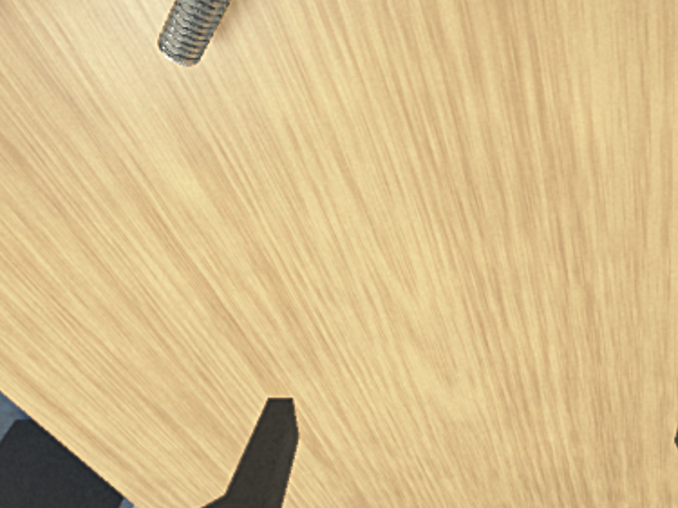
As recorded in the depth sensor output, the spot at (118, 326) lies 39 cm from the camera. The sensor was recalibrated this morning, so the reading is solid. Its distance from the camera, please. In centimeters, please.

39 cm

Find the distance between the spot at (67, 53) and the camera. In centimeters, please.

26.1 cm

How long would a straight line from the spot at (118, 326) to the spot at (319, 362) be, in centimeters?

12.5 cm

